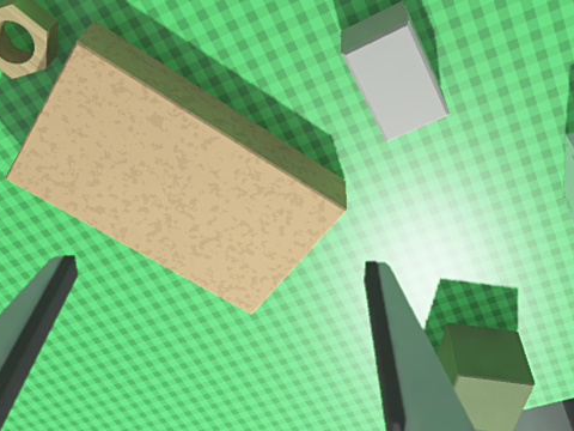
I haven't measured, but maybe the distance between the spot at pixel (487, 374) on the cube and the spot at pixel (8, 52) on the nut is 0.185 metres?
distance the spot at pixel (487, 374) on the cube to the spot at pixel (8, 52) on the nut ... 0.245 metres
